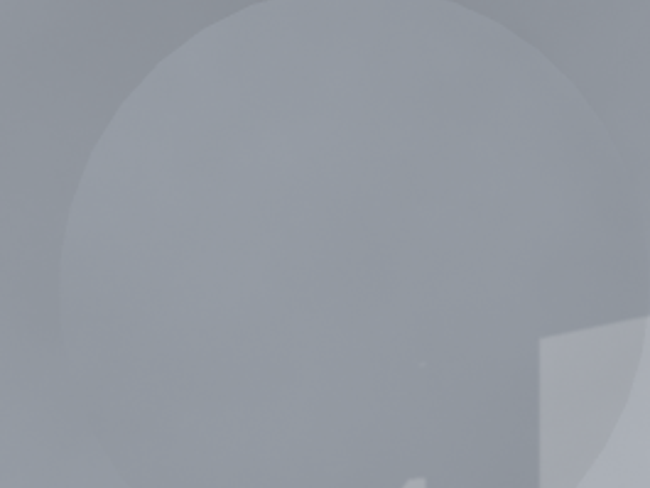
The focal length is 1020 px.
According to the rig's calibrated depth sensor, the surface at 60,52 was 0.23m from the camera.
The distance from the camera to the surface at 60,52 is 0.23m.
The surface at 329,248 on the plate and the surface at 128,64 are 0.06m apart.
